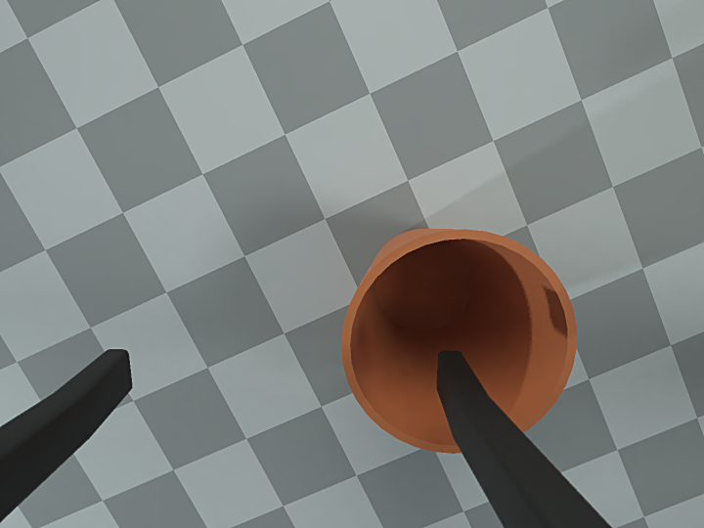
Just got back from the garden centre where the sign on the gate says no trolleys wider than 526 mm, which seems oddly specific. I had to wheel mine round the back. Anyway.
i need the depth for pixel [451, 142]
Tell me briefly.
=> Somewhere near 252 mm.
